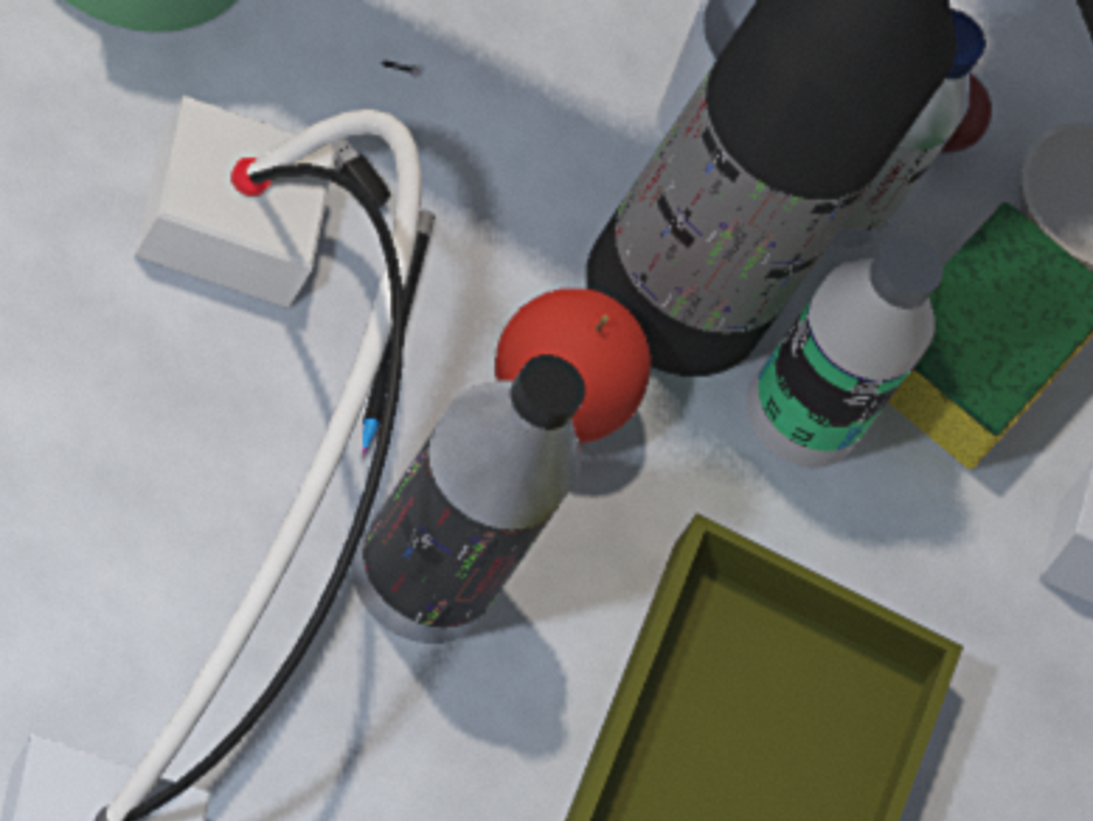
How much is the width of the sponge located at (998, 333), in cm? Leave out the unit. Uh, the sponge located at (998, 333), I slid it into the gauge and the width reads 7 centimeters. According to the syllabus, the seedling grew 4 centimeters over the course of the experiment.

7

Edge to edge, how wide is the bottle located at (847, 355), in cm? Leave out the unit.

6

